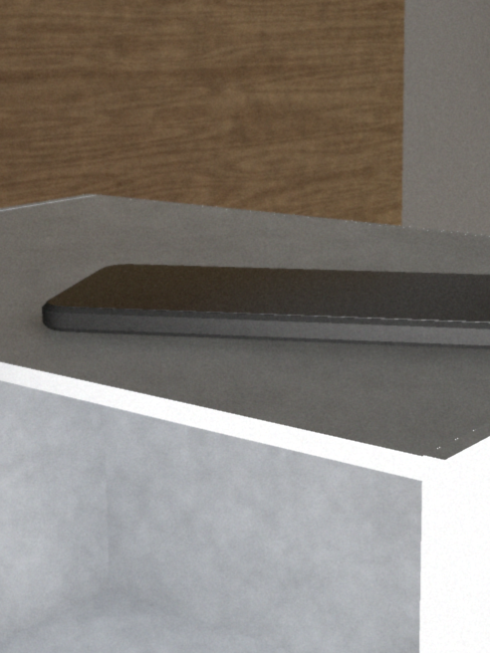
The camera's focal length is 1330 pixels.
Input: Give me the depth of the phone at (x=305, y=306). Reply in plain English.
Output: 421 mm, roughly.
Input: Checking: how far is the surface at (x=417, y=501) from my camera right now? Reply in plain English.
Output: 643 mm.
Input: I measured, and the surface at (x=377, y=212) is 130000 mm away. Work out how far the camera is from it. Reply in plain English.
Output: Roughly 5770 mm. The 130000 mm figure must have the wrong number or unit.
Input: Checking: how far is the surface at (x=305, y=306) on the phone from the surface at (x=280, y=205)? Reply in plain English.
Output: Close to 4898 mm.
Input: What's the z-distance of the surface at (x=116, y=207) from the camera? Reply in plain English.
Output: Depth: 692 mm.
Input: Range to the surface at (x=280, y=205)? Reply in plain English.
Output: The camera is 5294 mm from the surface at (x=280, y=205).
